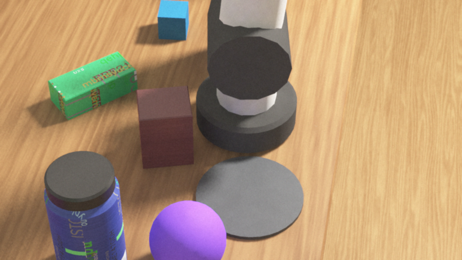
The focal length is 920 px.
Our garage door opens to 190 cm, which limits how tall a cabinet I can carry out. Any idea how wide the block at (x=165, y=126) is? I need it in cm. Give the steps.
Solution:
Distance ≈ 86.1 cm
Endpoints: (139, 129), (192, 125)
Apparent size = √((192 − 139)² + (129 − 125)²) = 53 px
Real size = distance × apparent size ÷ focal length = 86.1 × 53 ÷ 920 = 5.0 cm
